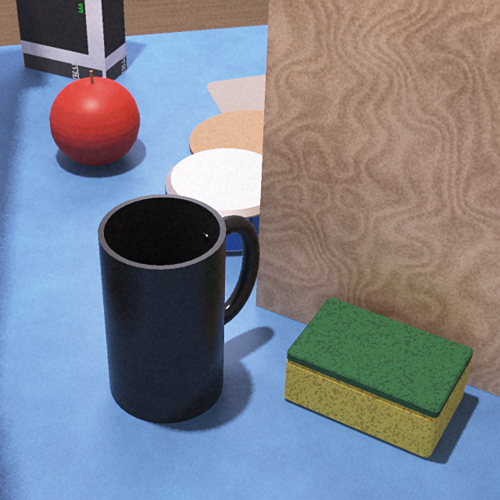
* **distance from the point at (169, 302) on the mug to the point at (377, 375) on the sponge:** 0.12 m
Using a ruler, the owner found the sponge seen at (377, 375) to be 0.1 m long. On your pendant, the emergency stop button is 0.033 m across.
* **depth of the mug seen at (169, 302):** 0.53 m
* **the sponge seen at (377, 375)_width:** 0.07 m
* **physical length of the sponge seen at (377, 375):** 0.1 m
